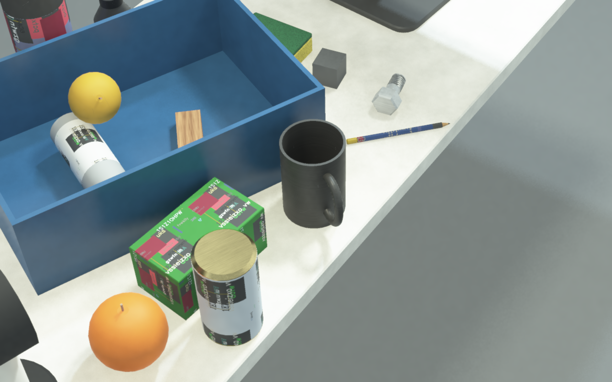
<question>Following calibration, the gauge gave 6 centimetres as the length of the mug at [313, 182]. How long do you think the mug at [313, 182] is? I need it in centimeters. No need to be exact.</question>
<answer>6 centimetres</answer>
